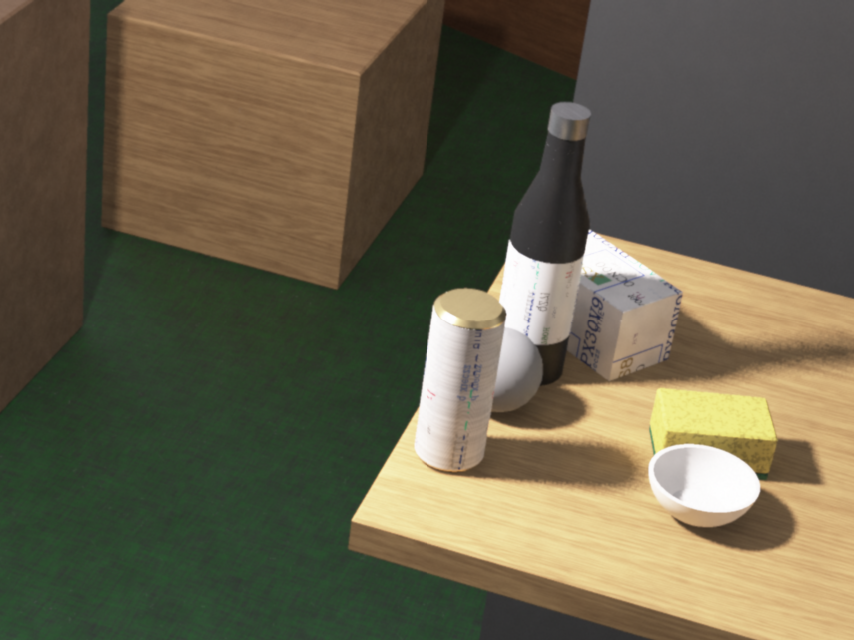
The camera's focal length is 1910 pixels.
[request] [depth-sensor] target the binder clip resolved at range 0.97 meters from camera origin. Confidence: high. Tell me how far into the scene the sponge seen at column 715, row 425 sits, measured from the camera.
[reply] ~1.45 meters.
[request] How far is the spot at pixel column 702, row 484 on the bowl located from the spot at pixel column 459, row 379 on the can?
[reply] ~0.21 meters.
